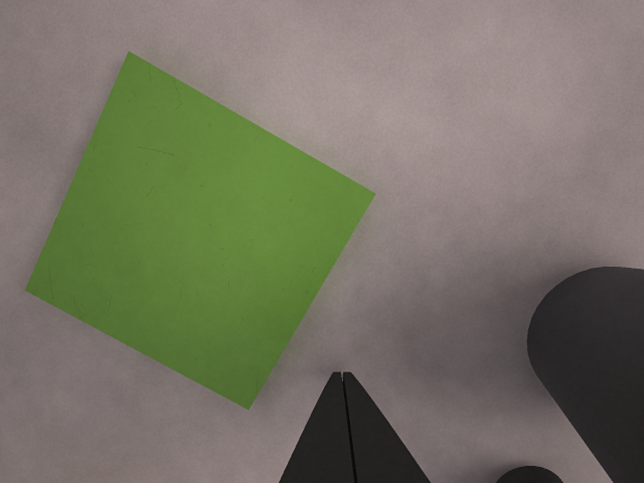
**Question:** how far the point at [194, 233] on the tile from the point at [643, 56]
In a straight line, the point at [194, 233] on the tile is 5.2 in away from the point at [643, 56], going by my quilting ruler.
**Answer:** Going straight from the point at [194, 233] on the tile to the point at [643, 56] covers 5.2 in.

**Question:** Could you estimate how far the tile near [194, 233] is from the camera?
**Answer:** The distance between the lens and the tile near [194, 233] is 4 in.

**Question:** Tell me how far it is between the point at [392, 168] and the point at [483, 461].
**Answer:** The point at [392, 168] and the point at [483, 461] are 3.9 in apart.

